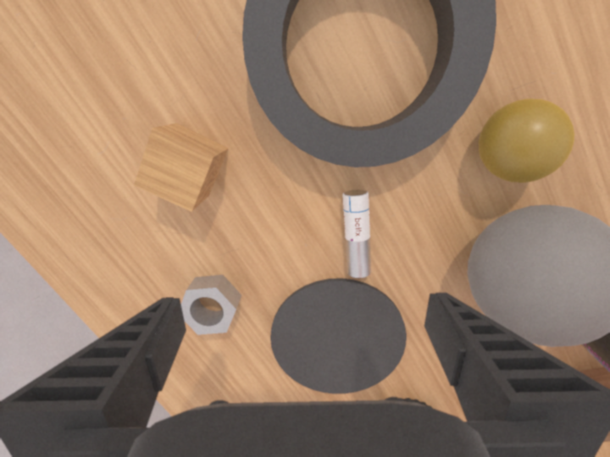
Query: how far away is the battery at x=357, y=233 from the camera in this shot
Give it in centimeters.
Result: Looks like 20.3 centimetres.
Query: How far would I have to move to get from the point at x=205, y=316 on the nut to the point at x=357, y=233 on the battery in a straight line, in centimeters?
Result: I get 11.3 centimetres.
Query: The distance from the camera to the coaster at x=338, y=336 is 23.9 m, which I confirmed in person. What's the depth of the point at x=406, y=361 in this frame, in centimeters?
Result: Roughly 24.9 centimetres from the viewpoint.
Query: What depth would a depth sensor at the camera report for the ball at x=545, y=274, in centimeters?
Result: It's about 15.4 centimetres away.
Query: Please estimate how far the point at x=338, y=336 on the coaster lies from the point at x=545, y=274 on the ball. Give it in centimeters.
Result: Roughly 12.8 centimetres in a straight line.
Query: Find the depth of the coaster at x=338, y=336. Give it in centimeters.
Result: That 23.9 m doesn't fit this picture. I'd estimate 23.9 centimetres.
